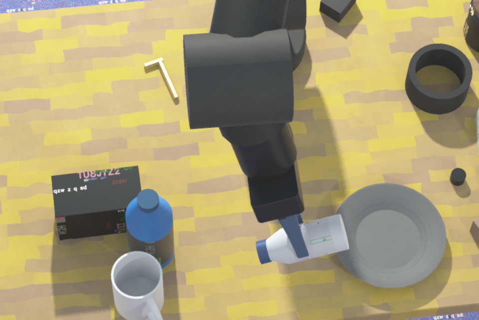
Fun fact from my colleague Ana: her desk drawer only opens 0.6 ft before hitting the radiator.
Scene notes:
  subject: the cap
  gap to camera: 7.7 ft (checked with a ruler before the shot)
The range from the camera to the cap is 7.7 ft.
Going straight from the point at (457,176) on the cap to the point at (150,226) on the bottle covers 1.6 ft.
